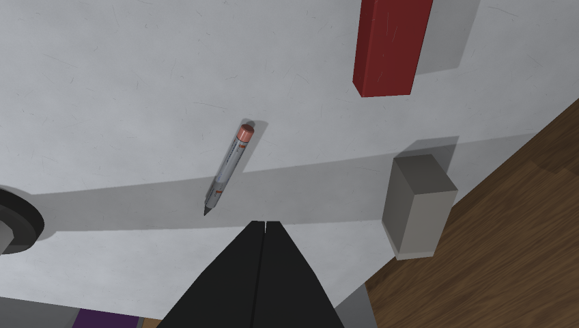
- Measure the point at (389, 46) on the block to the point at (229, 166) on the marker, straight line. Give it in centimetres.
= 17.8
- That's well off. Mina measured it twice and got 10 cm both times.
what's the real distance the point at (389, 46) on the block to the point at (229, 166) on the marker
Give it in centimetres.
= 10
